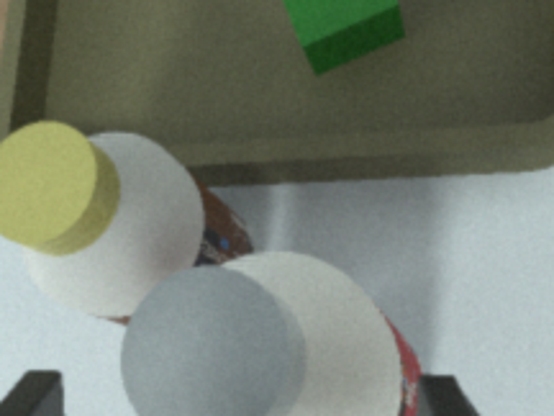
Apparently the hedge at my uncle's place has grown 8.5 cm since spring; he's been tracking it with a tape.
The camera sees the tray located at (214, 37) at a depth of 31.2 cm.
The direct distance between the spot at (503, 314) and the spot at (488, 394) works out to 2.6 cm.
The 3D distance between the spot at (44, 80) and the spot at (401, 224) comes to 15.6 cm.
